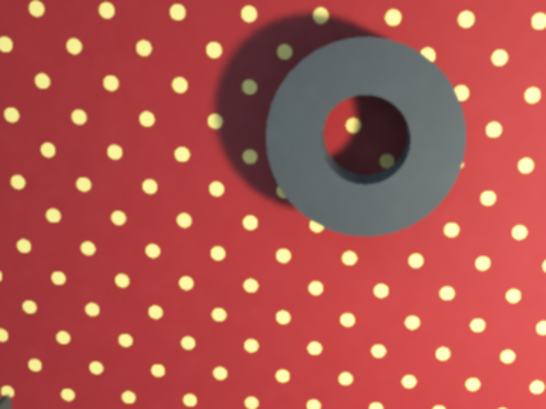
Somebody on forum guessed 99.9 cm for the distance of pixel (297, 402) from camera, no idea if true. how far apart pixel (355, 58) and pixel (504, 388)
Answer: 15 cm
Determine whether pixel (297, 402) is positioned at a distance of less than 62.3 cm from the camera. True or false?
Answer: true
